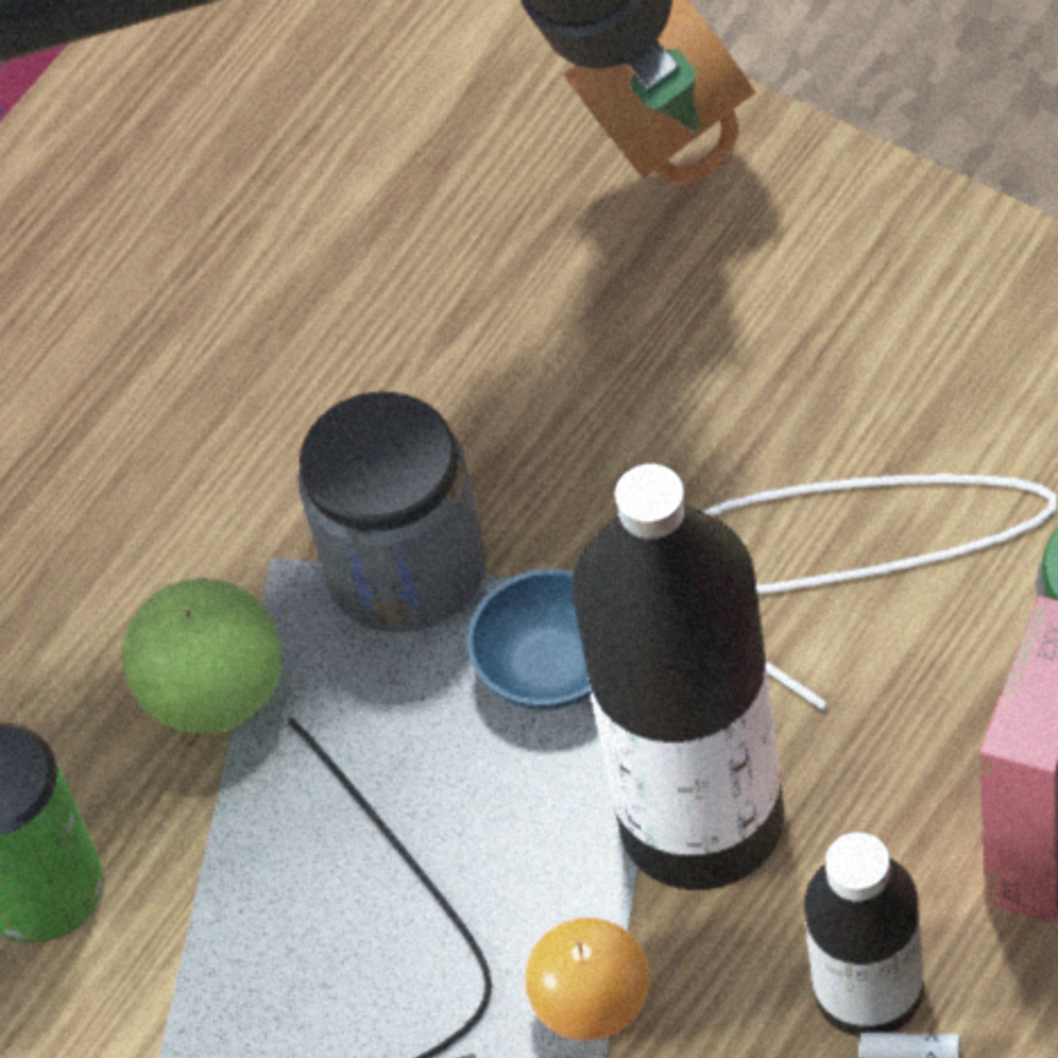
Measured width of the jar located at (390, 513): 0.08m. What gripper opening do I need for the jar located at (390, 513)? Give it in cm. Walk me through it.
Real size = 8.0 cm (from the question)
Answer: 8.0 cm
